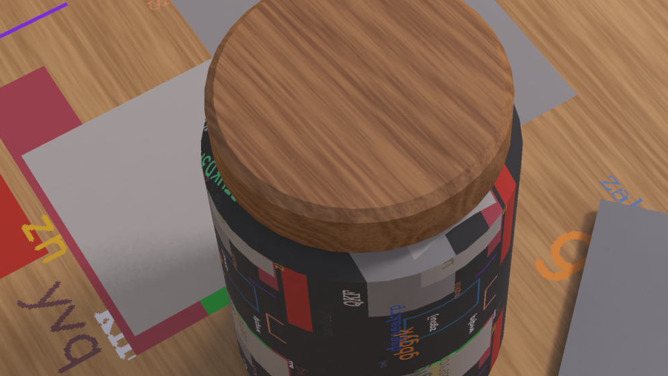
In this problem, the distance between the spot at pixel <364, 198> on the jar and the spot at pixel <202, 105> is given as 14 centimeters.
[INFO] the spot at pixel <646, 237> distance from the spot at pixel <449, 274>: 9.6 centimeters.
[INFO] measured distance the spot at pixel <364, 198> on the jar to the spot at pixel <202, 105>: 14 centimeters.
